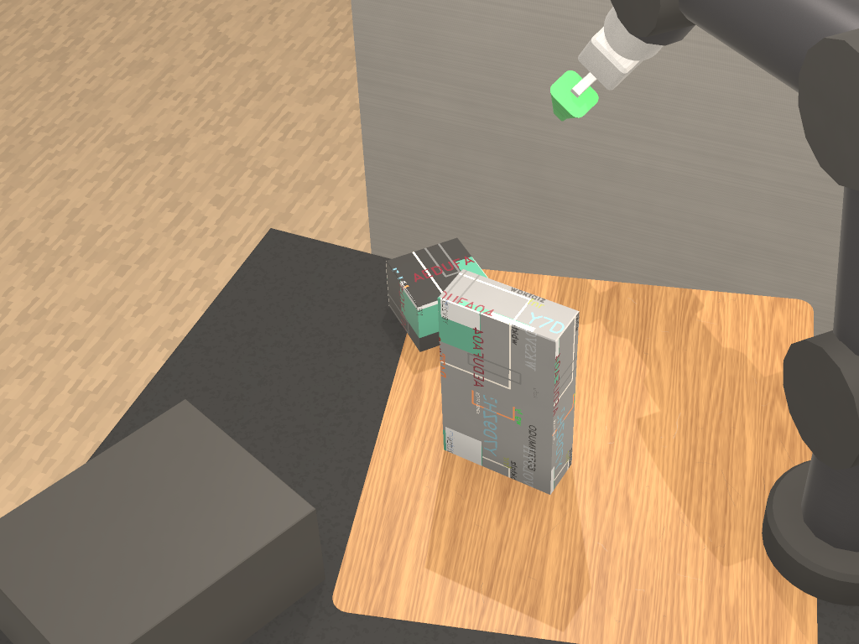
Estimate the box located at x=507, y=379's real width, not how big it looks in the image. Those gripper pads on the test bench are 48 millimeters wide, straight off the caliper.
103 millimeters

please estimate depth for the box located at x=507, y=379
1062 millimeters

